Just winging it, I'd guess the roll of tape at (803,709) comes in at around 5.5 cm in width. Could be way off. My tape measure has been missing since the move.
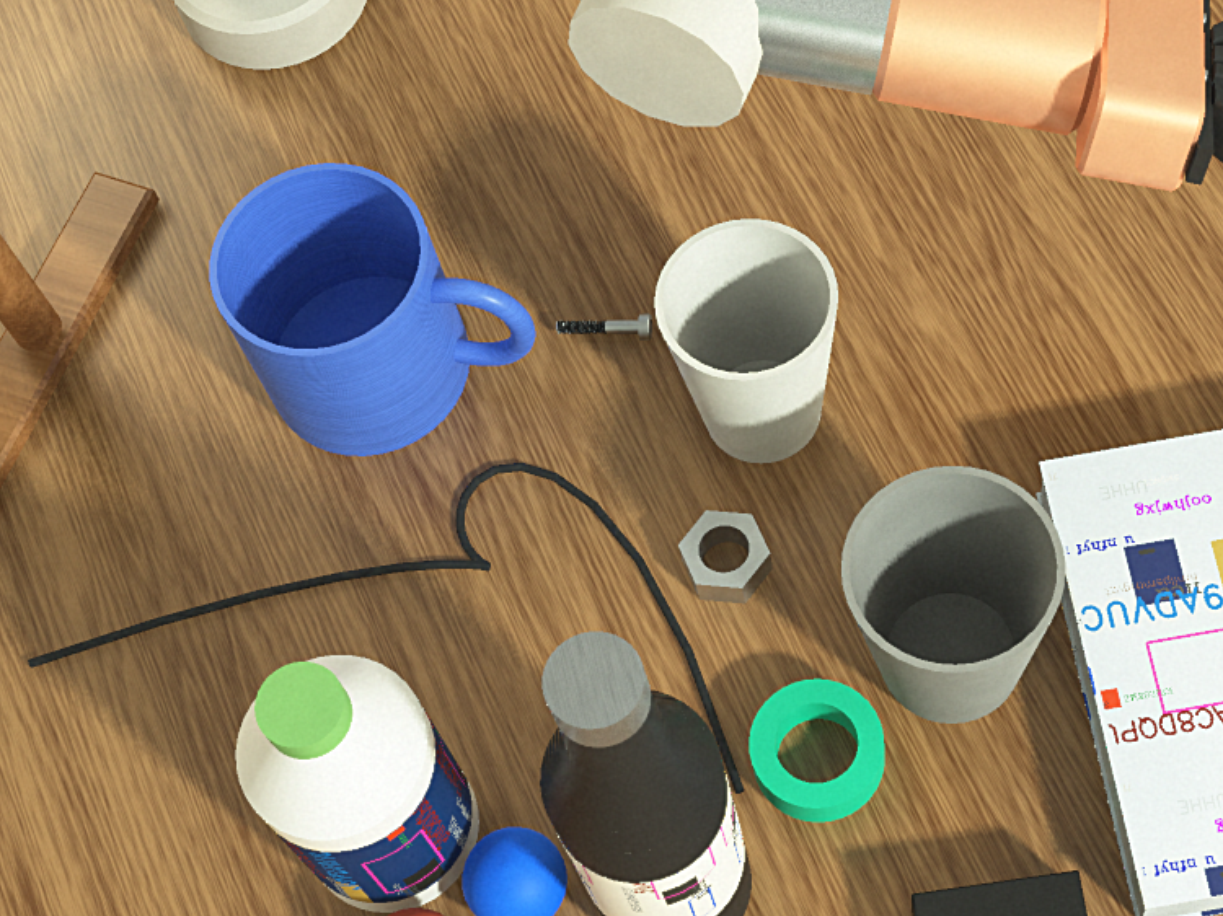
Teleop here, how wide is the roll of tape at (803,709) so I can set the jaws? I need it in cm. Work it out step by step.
Depth ≈ 87.0 cm
Endpoints: (751, 756), (883, 745)
Size in pixels = √((883 - 751)² + (756 - 745)²) = 132 px
Focal length ≈ 2290 px
Physical size = depth · size in pixels / focal length = 87.0 · 132 / 2290 = 5.0 cm
